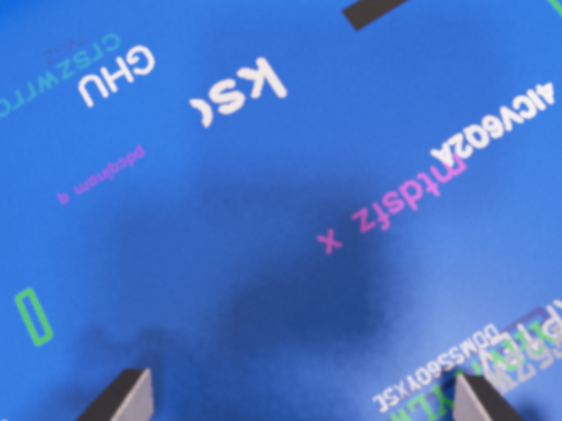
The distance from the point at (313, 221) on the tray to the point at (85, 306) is 6.4 centimeters.
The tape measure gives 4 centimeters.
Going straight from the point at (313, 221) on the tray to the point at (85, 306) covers 4 centimeters.
